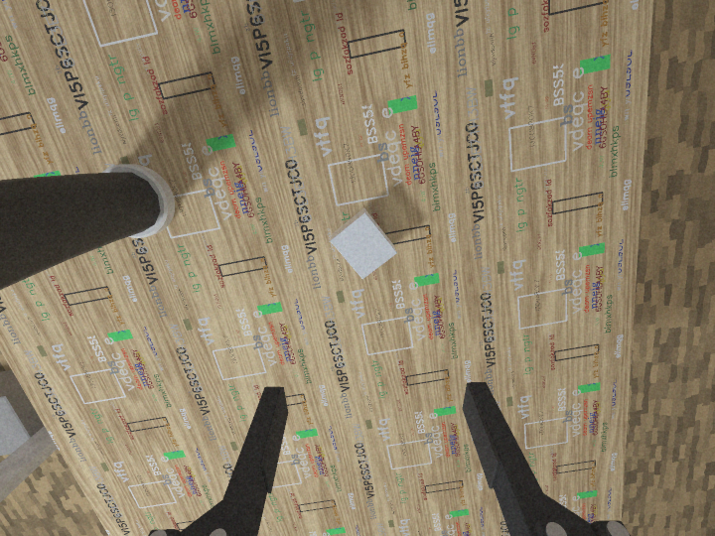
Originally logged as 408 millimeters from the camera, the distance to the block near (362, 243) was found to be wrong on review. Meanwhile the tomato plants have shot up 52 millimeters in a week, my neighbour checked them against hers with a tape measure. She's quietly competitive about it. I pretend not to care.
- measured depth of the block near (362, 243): 396 millimeters.
